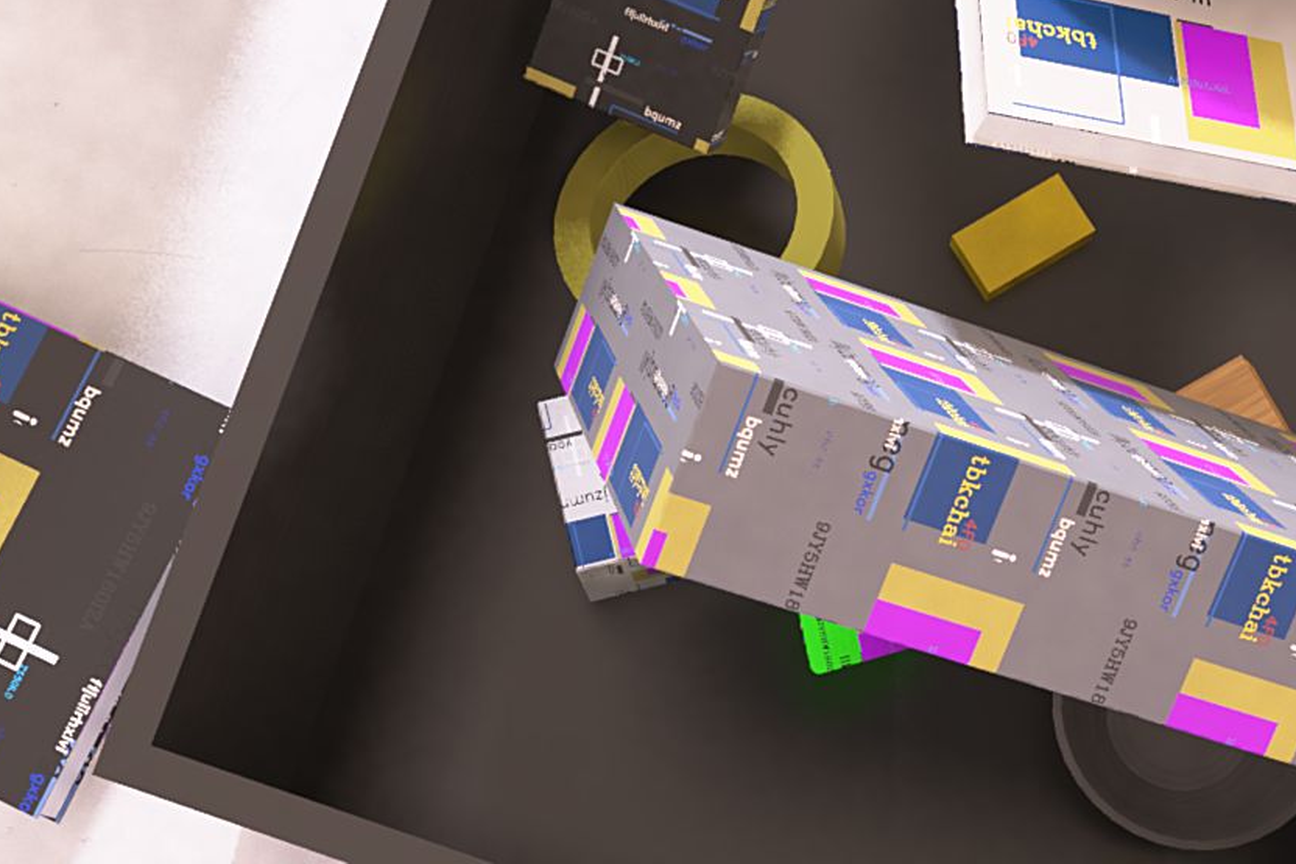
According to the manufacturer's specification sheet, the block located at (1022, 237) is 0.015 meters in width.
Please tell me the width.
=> 0.015 meters
